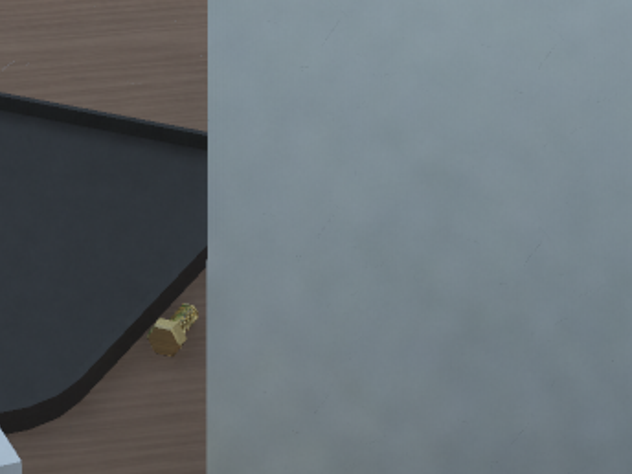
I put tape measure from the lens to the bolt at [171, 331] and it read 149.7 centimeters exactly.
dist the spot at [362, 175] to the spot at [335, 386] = 11.7 centimeters
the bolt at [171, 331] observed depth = 149.7 centimeters
